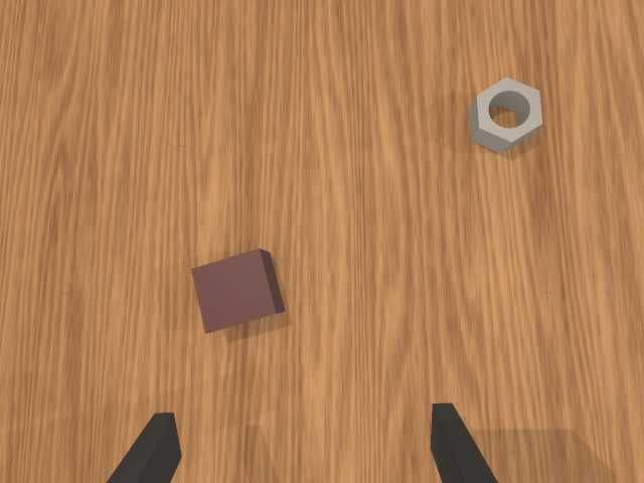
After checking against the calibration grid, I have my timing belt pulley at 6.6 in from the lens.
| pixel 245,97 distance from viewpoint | 7.4 in. |
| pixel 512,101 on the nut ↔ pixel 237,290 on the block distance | 5.8 in. |
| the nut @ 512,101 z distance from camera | 6.4 in. |
